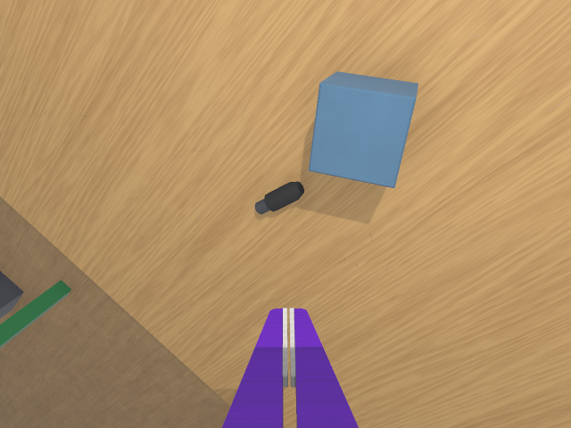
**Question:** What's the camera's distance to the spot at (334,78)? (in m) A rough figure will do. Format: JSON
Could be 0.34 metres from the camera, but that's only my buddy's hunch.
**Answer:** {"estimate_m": 0.27}

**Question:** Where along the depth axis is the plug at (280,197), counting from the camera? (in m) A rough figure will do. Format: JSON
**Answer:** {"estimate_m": 0.34}

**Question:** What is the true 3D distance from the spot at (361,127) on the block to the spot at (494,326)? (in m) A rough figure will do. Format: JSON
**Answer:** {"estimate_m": 0.22}

